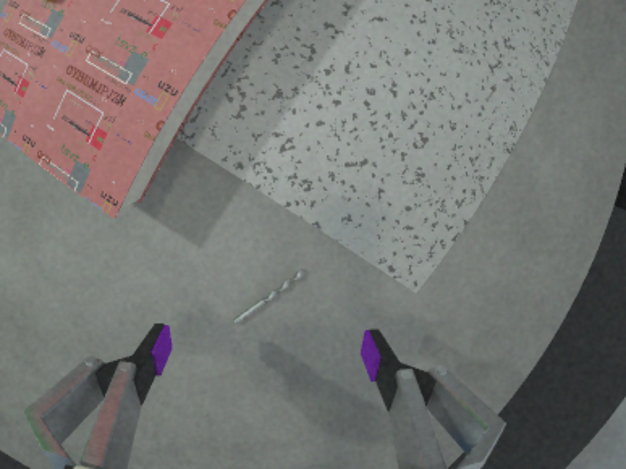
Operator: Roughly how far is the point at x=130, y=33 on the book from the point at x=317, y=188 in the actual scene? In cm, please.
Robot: Somewhere around 11.8cm.
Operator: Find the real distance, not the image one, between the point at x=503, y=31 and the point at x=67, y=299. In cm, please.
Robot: I'd say 33.1cm.
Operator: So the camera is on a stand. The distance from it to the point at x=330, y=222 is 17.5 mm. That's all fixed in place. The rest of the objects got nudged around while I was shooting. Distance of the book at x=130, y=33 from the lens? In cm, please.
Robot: 10.3cm.
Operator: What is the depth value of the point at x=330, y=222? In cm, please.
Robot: It looks closer to 17.5cm, so I'd double-check that 17.5 mm.
